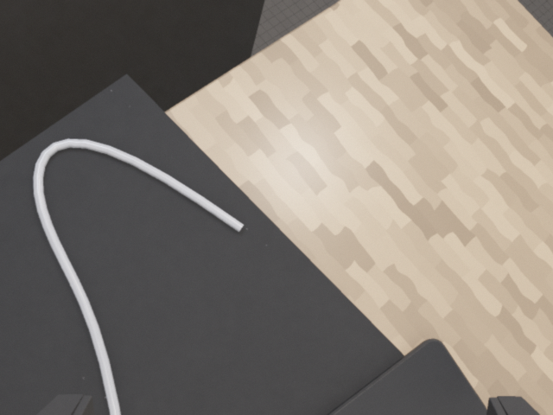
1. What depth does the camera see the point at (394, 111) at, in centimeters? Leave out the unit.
48.5
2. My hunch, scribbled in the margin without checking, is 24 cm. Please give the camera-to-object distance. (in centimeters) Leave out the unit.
48.5
